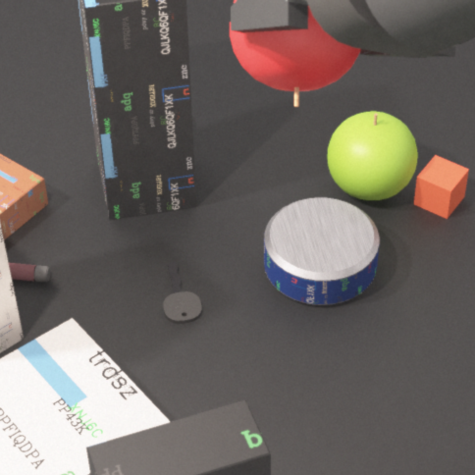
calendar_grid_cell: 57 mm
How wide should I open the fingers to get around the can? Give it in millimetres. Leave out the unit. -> 83
